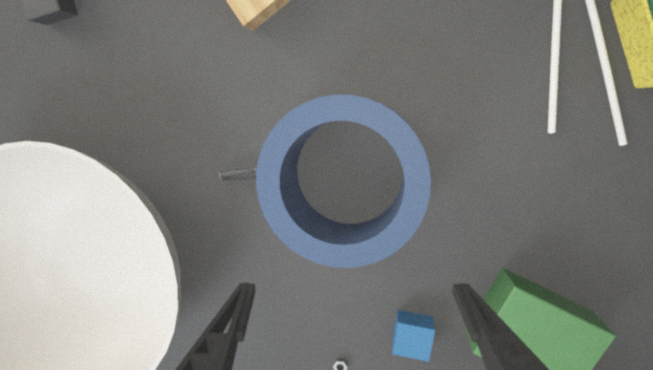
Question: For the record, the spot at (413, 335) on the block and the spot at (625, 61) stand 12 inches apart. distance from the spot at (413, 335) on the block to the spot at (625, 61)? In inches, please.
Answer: 12 inches

